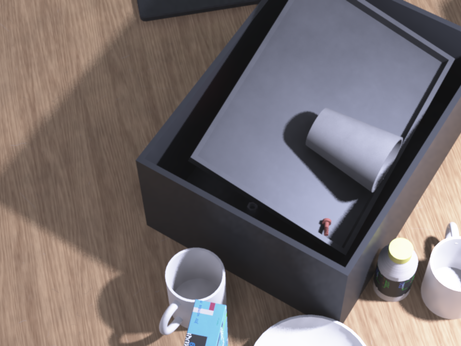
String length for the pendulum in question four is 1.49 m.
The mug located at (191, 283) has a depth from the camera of 1.43 m.
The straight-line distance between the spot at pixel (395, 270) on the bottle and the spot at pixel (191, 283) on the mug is 0.27 m.
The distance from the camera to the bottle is 1.35 m.
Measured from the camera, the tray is 1.41 m away.
